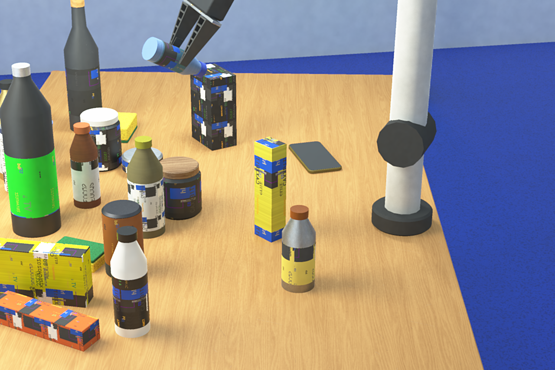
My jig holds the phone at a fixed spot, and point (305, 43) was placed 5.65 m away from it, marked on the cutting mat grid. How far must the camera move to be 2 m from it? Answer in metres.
3.65

